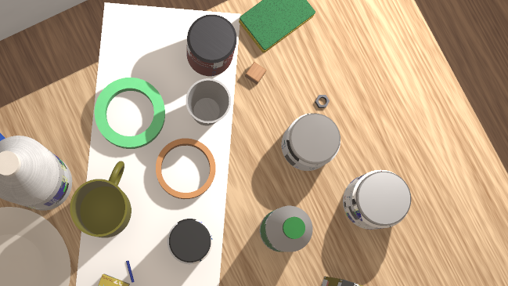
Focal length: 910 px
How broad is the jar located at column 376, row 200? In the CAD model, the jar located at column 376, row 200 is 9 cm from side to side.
9 cm.

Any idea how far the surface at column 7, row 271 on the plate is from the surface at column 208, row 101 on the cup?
Approx. 35 cm.

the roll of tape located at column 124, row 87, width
Approx. 9 cm.

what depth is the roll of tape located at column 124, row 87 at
Approx. 120 cm.

